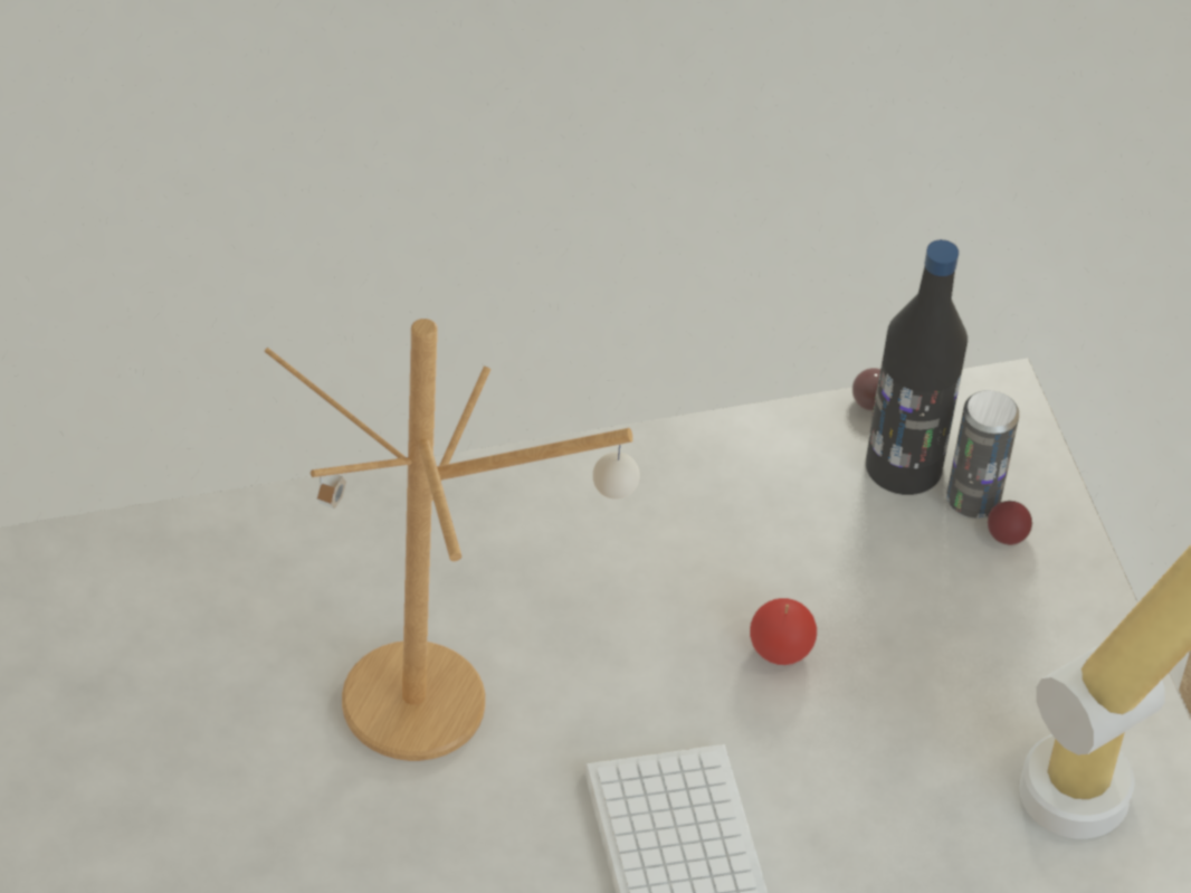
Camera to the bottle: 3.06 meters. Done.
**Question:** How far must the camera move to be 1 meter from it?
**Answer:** It works out to 2.06 meters.

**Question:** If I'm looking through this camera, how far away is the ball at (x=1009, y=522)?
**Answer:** Along the camera's viewing axis, the ball at (x=1009, y=522) is 3.11 meters out.

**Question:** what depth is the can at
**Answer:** The camera sees the can at a depth of 3.09 meters.

